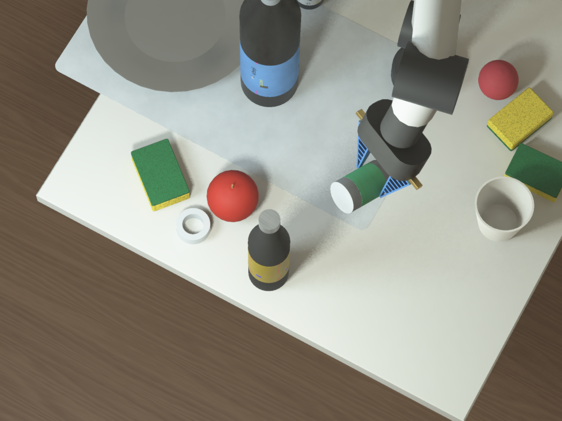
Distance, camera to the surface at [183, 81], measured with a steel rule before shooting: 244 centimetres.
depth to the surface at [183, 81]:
244 centimetres.
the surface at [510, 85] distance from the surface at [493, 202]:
14 centimetres.
